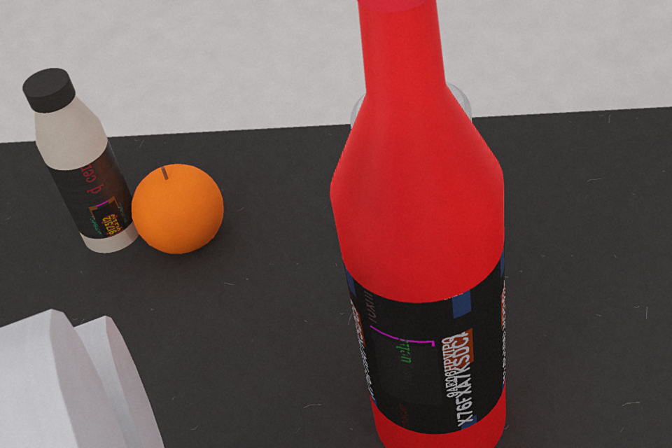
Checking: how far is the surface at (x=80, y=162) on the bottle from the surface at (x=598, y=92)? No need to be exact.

53 inches

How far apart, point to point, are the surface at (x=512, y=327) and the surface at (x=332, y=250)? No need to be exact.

5 inches

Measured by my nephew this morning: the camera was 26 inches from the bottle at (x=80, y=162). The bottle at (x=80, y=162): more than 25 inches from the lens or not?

yes

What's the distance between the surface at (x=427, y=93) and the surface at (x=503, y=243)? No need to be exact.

4 inches

